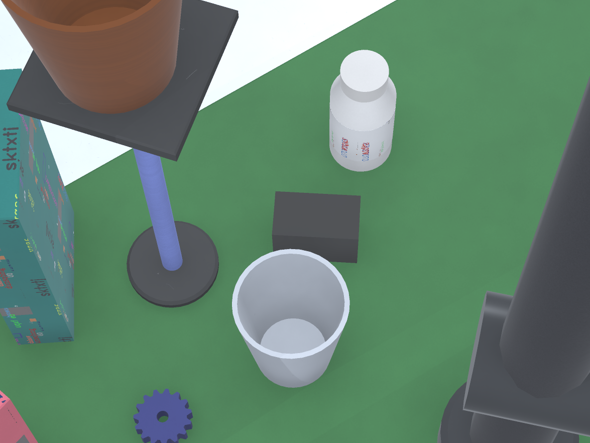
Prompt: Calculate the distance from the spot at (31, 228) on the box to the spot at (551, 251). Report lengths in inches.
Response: 12.9

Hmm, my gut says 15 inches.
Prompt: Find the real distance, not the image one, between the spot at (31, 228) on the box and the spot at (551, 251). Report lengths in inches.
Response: 12.9

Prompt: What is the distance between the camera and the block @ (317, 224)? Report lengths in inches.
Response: 35.1

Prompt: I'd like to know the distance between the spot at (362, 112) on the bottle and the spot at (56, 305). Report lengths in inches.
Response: 8.7

